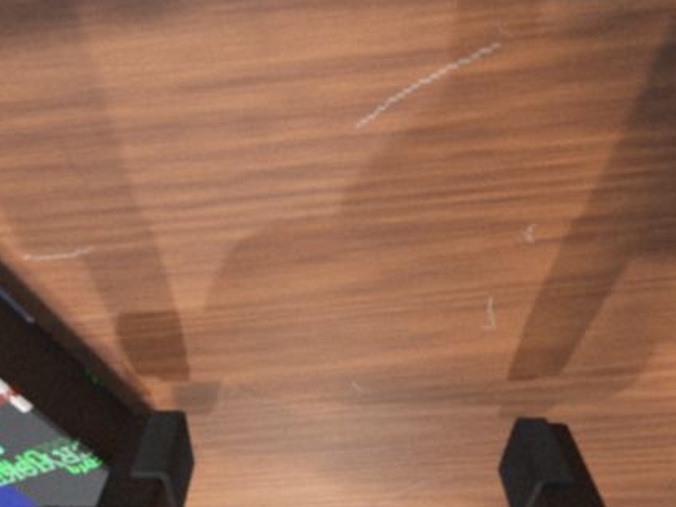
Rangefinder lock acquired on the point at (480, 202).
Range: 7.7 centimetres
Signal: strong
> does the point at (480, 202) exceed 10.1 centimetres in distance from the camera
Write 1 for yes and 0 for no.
0
